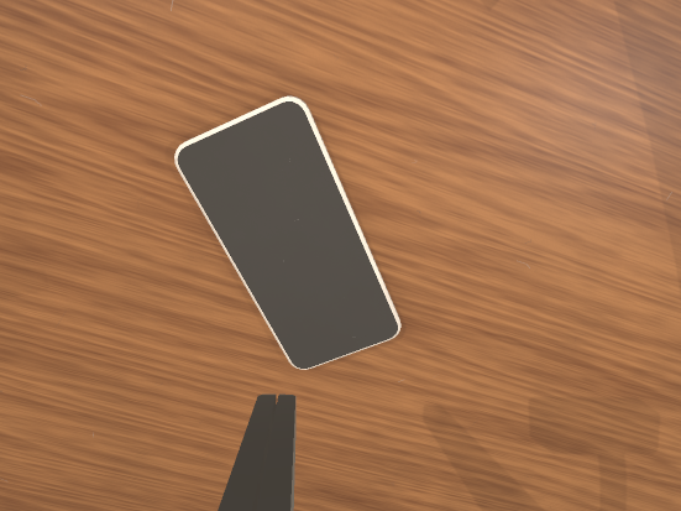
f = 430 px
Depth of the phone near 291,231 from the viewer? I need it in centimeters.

about 23 cm

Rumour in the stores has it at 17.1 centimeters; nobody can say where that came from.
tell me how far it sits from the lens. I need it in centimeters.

about 23 cm

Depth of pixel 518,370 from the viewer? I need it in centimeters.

about 28.3 cm

